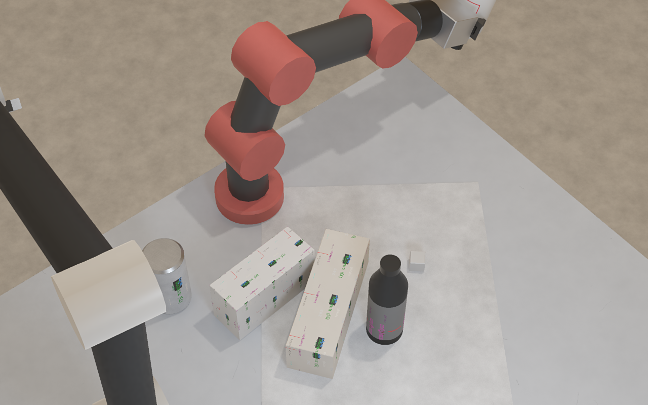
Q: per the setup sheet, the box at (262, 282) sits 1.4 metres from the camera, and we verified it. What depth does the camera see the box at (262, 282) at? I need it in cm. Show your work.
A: Depth ≈ 140.0 cm (from the question)
Answer: 140.0 cm
